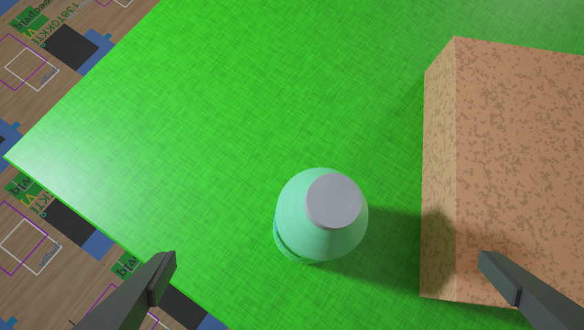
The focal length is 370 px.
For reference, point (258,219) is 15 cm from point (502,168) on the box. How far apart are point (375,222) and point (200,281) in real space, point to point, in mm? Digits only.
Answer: 119
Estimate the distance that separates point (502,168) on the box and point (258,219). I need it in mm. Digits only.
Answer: 150
